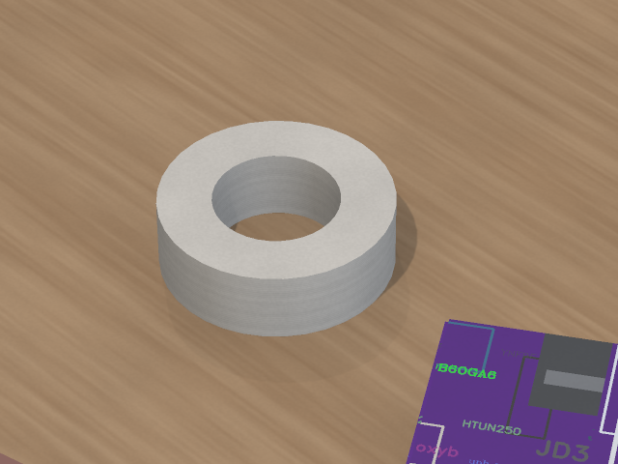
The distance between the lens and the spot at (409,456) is 701 mm.
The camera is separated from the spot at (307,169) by 788 mm.
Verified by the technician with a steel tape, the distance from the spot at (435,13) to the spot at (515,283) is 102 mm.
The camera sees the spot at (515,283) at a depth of 720 mm.
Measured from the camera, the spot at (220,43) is 786 mm away.
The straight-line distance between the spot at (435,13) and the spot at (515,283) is 102 mm.
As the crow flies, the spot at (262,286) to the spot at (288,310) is 9 mm.
